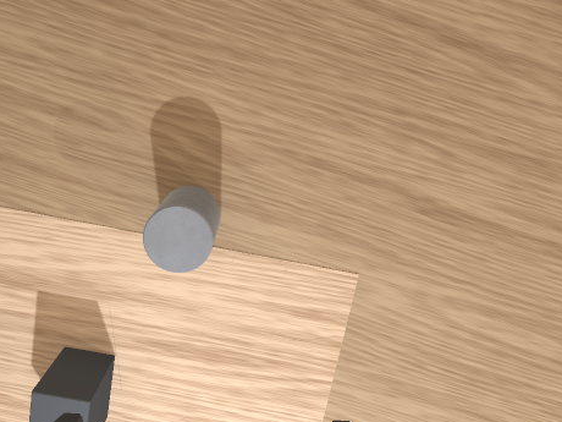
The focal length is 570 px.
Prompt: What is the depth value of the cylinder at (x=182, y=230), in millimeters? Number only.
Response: 397

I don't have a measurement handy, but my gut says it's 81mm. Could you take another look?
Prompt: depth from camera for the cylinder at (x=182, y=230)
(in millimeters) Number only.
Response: 397

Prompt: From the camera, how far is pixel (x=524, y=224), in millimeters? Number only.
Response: 477

